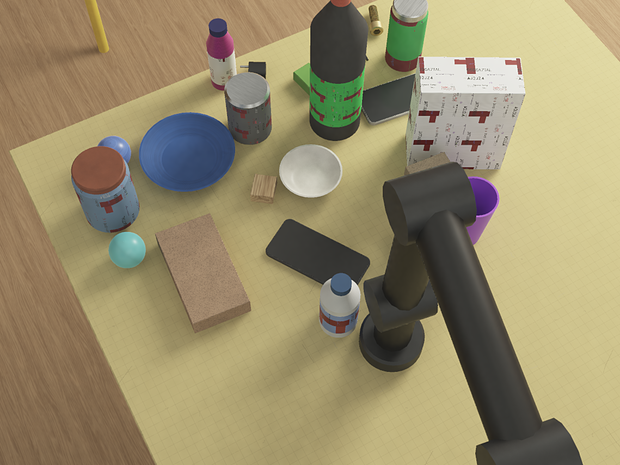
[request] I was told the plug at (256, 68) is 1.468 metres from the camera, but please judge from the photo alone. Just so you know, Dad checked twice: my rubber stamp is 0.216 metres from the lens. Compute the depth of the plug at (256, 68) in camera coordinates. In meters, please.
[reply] 1.627
